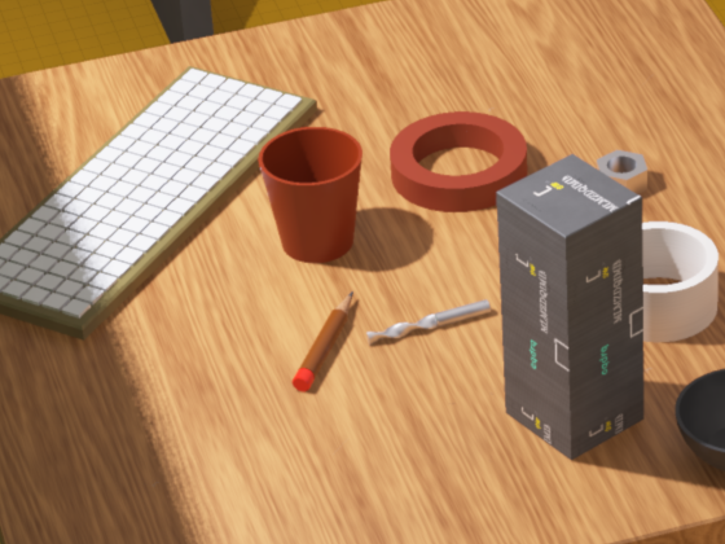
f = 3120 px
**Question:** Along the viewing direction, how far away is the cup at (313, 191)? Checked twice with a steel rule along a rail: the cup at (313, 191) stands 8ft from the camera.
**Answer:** Depth: 8ft.

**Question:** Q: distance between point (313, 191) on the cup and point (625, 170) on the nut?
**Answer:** I get 0.9ft.

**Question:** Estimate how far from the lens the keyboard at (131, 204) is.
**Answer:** 8.4ft.

